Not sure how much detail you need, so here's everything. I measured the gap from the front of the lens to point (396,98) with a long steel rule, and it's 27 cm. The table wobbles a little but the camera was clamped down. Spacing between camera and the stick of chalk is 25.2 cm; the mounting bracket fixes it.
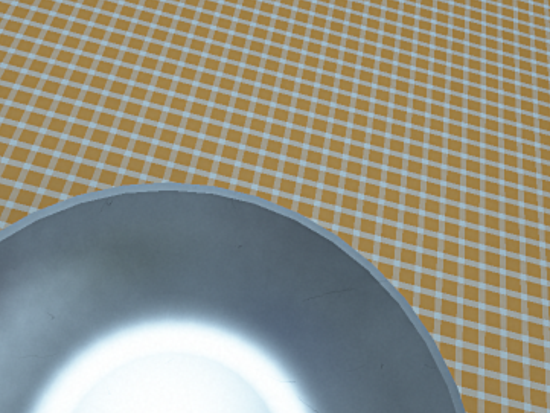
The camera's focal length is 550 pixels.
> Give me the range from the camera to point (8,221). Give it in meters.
The camera is 0.197 m from point (8,221).
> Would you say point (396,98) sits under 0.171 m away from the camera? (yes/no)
no
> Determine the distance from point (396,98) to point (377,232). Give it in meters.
0.073 m
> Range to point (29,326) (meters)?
Depth: 0.168 m.
